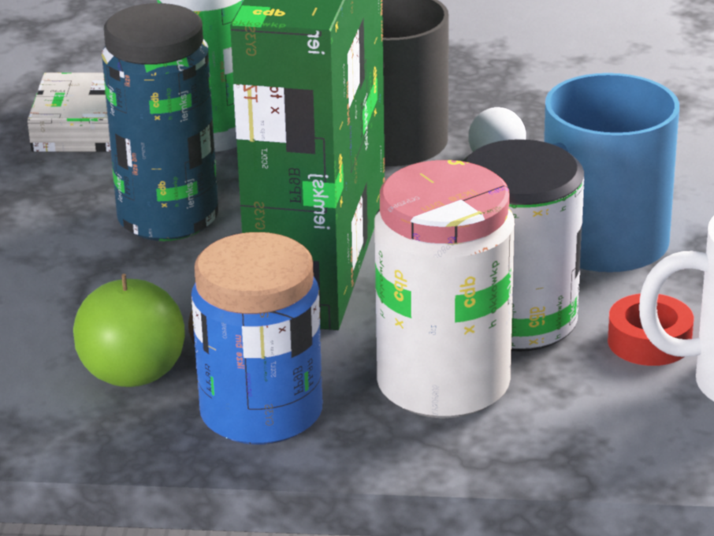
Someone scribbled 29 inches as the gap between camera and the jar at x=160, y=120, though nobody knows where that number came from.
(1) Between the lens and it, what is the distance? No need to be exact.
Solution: approx. 52 inches
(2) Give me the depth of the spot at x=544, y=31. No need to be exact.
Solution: approx. 65 inches
